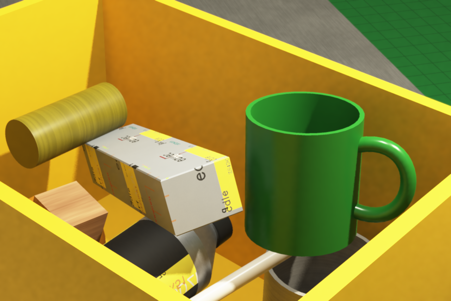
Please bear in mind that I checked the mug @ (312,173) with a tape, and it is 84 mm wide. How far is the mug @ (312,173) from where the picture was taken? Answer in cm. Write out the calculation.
Actual size = 8.4 cm (as stated)
Edges: (245, 173), (415, 175)
Size in the image = sqrt((415 - 245)^2 + (175 - 173)^2) = 170 px
Focal length: about 910 px
Depth = focal length * actual size / size in the image = 910 * 8.4 / 170 = 45.0 cm
